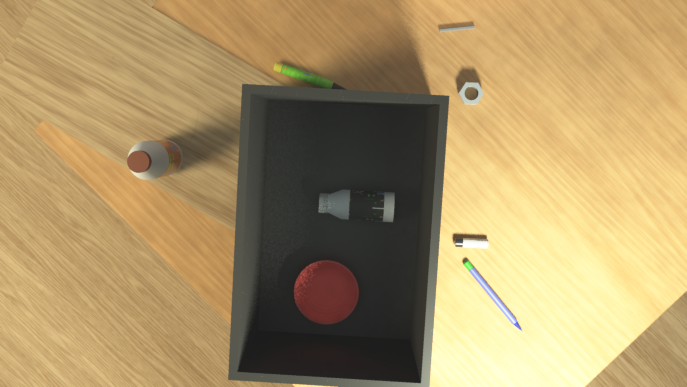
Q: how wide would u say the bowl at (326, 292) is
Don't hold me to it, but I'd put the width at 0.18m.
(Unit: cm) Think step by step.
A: Depth ≈ 123.5 cm
Opposite edges: (294, 292), (358, 292)
Size in the image = 358 − 294 = 64 px
Focal length ≈ 810 px
Real size = depth × size in the image ÷ focal length = 123.5 × 64 ÷ 810 = 9.8 cm
